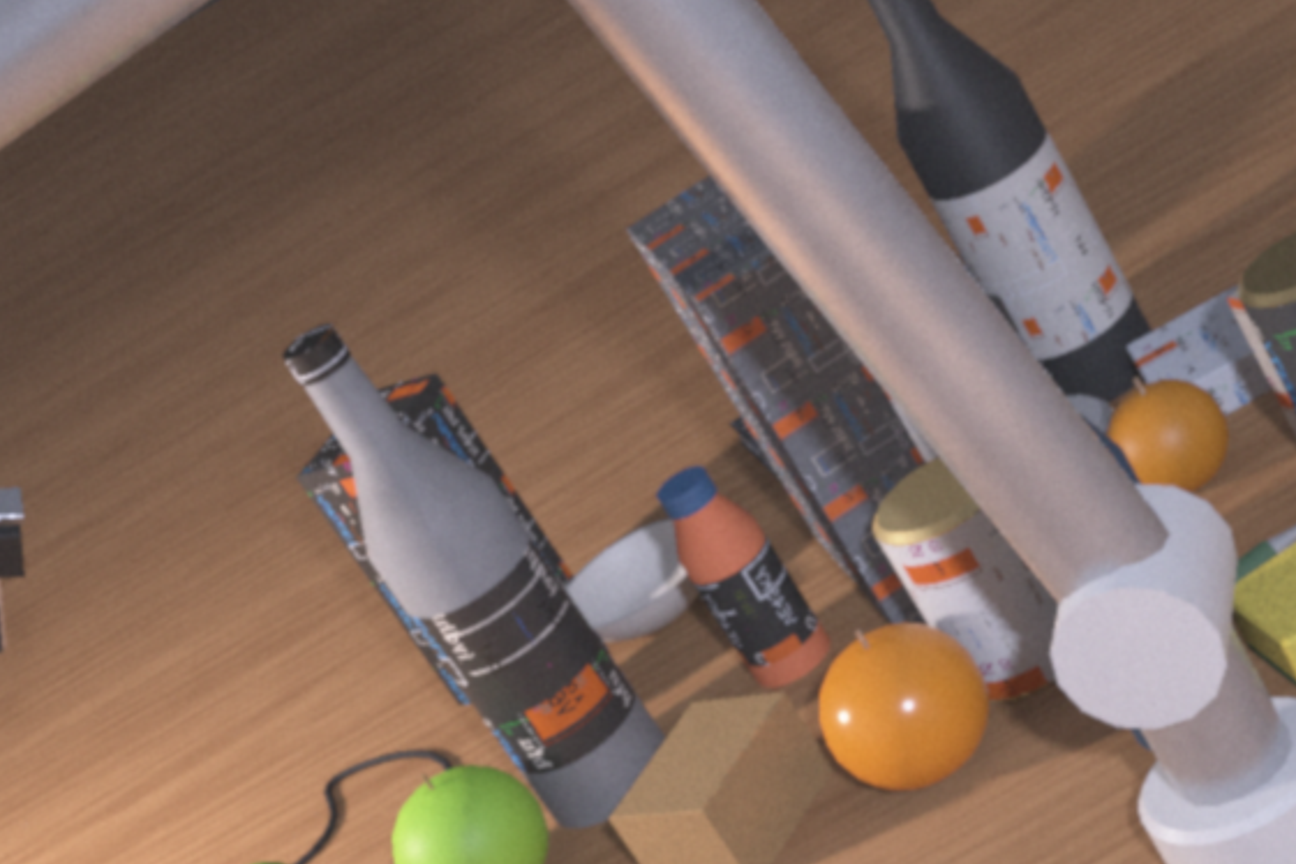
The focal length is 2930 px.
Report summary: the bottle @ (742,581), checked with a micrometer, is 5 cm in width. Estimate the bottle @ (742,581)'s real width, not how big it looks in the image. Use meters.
0.05
